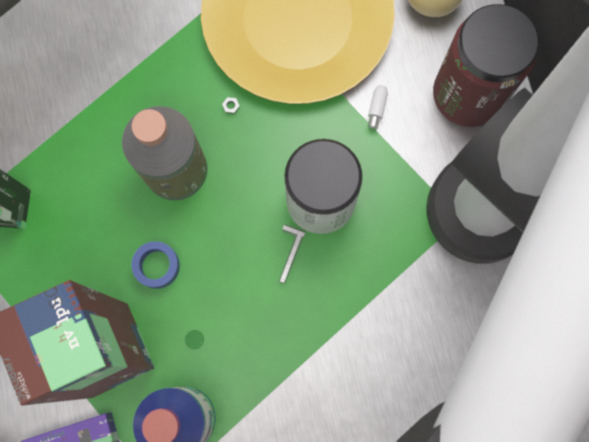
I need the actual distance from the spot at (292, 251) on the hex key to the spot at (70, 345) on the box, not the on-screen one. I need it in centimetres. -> 28.5
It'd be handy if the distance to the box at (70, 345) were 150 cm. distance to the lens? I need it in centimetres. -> 61
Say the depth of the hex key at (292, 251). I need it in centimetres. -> 82.8
